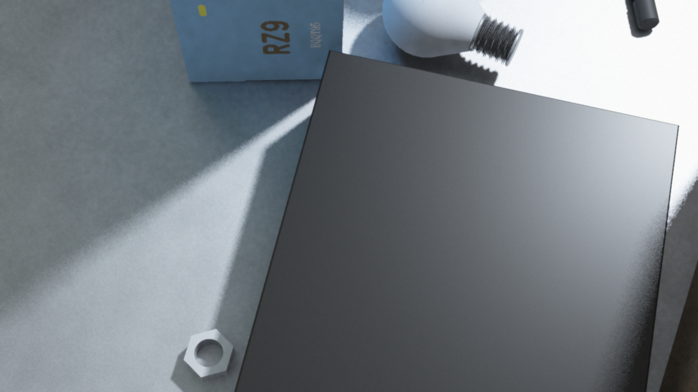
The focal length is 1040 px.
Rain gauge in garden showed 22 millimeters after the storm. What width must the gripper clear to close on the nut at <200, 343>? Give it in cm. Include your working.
Distance from the camera: about 37.9 cm
Endpoints: (190, 336), (228, 373)
Size in pixels = sqrt((228 - 190)^2 + (373 - 336)^2) = 53 px
Real size = distance from the camera * size in pixels / focal length = 37.9 * 53 / 1040 = 1.9 cm
